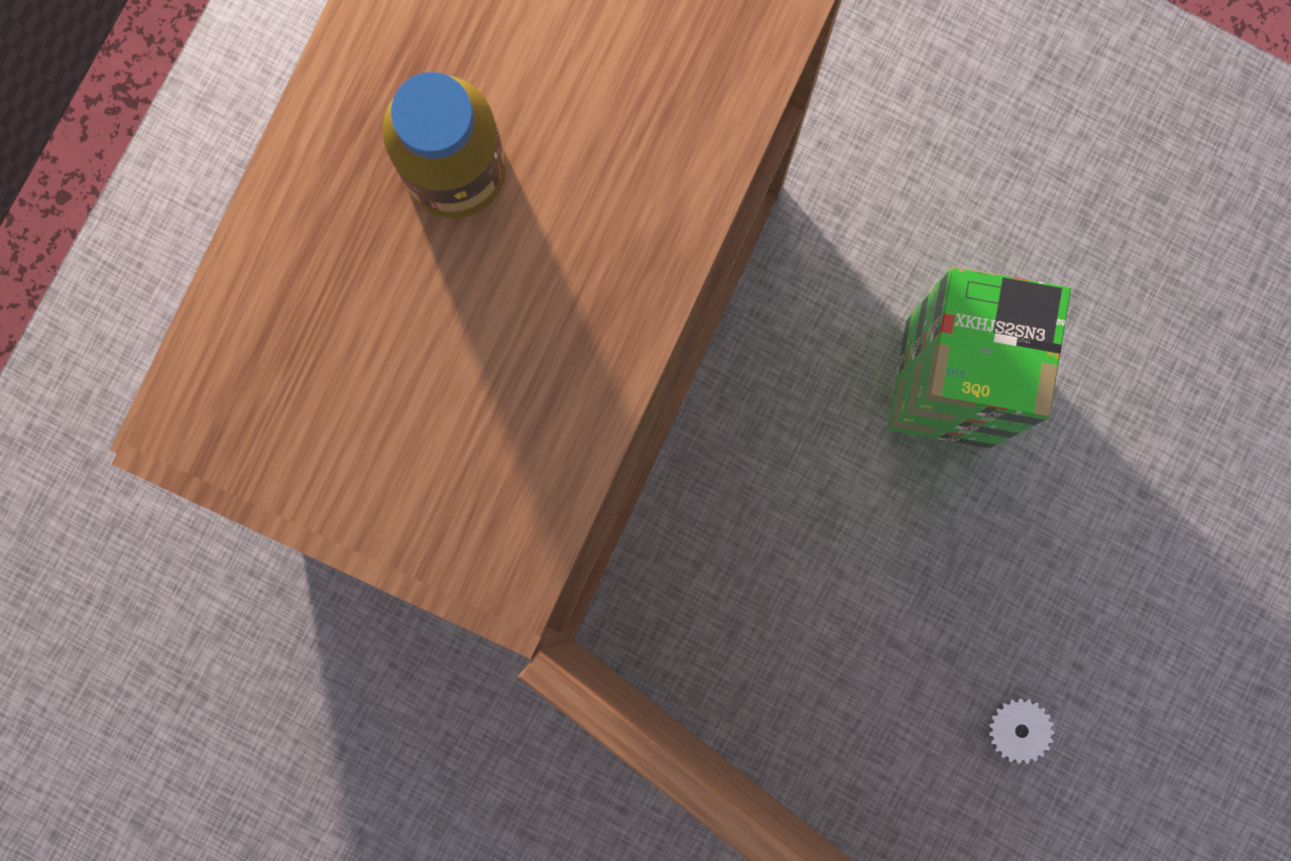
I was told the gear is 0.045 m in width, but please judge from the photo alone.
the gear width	0.039 m
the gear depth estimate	1.312 m
